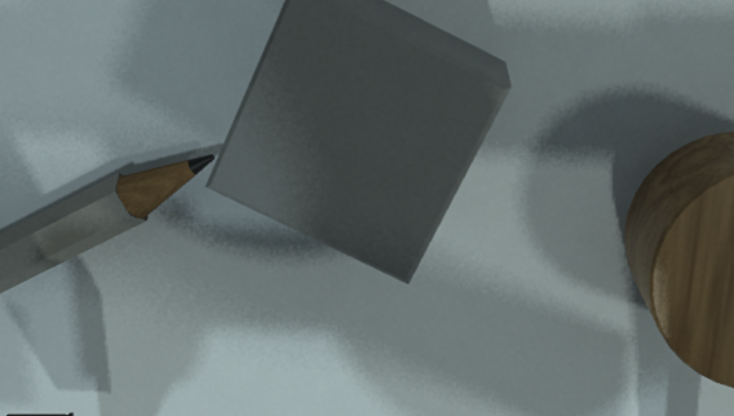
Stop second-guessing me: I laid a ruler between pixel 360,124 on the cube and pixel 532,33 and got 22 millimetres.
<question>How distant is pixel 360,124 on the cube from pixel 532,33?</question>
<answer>22 millimetres</answer>
